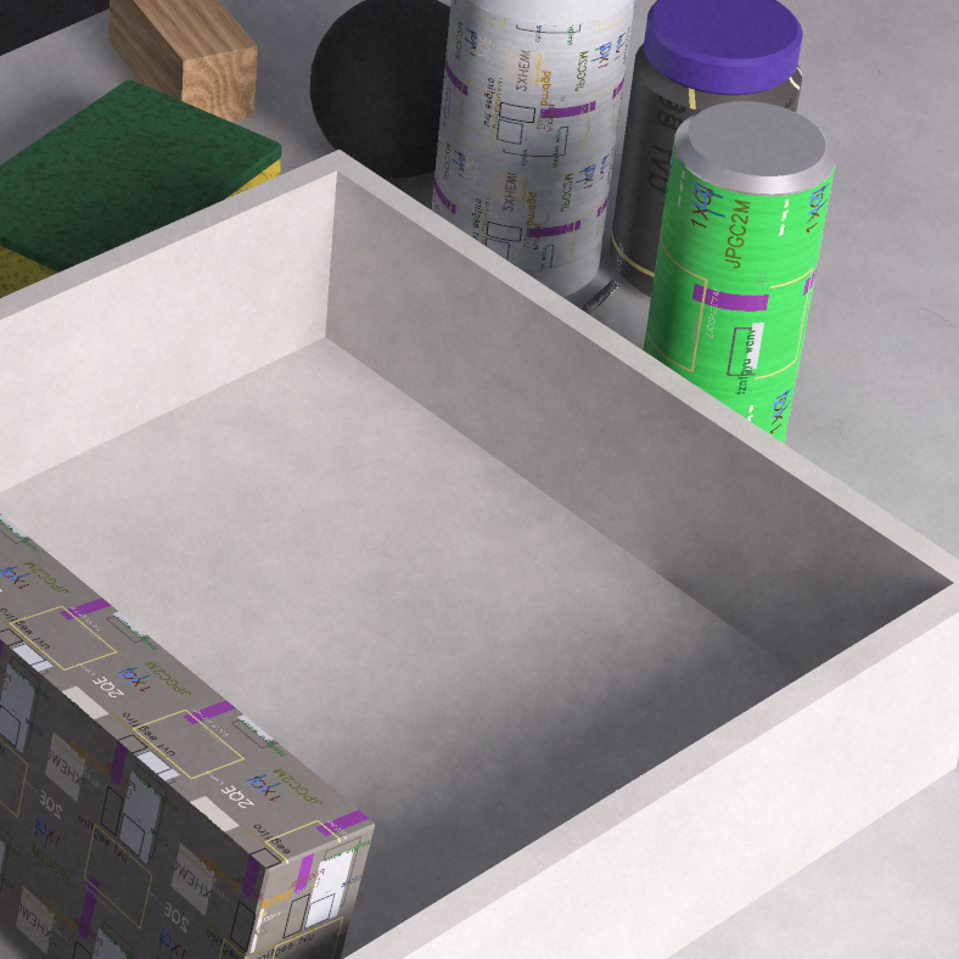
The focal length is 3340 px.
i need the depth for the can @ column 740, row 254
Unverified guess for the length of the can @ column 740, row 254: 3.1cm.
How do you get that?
Physical size ≈ 9.8 cm
Opposite edges: (710, 395), (763, 104)
Size in pixels = √((763 - 710)² + (395 - 104)²) = 296 px
Depth = focal length · physical size / size in pixels = 3340 · 9.8 / 296 = 110.6 cm
